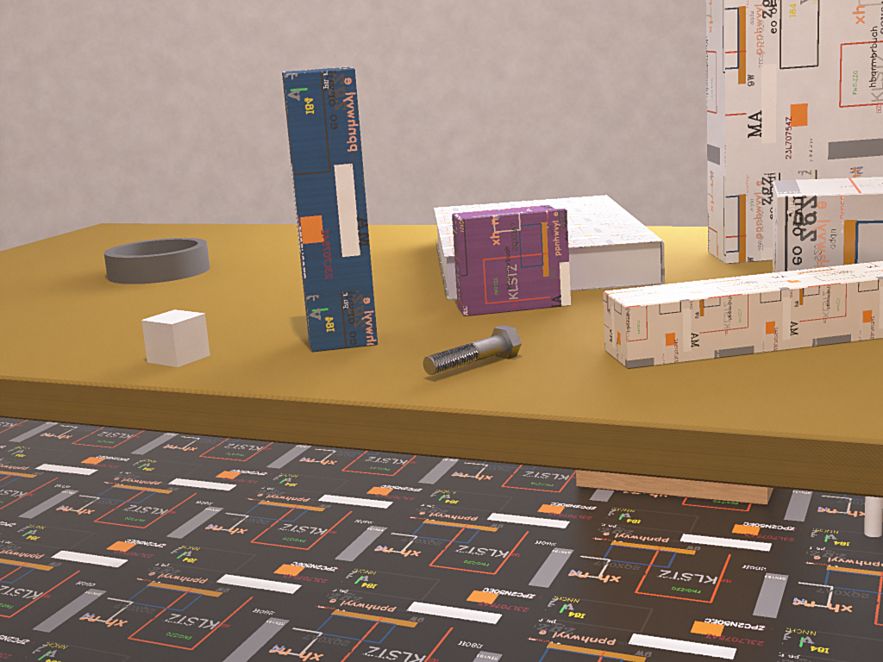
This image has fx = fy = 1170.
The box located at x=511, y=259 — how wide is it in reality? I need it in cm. 8.3 cm.
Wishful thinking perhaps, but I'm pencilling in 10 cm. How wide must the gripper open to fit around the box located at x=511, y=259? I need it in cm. 8.3 cm.
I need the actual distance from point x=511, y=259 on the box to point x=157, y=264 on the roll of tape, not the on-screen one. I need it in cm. 35.8 cm.
